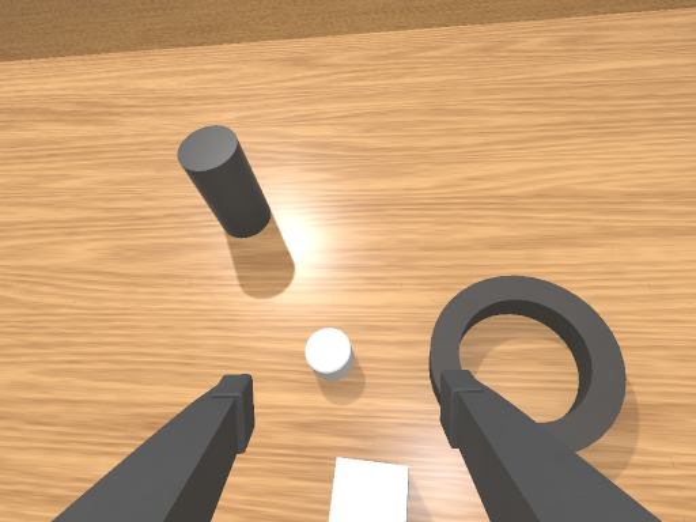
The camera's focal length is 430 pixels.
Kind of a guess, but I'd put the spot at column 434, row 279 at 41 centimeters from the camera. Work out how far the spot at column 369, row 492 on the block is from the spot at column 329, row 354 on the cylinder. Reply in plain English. About 8.5 centimeters apart.
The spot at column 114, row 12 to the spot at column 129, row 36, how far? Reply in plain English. About 24.9 centimeters apart.
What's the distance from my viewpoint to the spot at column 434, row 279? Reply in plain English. 32 centimeters, roughly.
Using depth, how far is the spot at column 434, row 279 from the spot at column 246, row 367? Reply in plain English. I get 15 centimeters.
